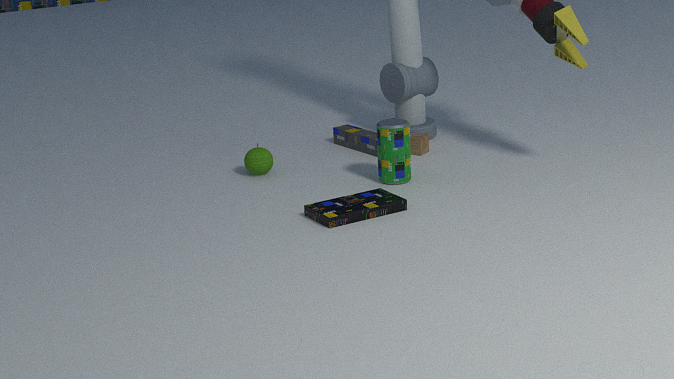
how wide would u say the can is 0.2 feet
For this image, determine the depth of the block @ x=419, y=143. 8.4 feet
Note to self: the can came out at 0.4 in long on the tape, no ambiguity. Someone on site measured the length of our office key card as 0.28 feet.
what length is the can About 0.4 feet, going by the photo. Is 0.4 in a typo?
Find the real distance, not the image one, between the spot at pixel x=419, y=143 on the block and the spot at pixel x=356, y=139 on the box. 0.5 feet
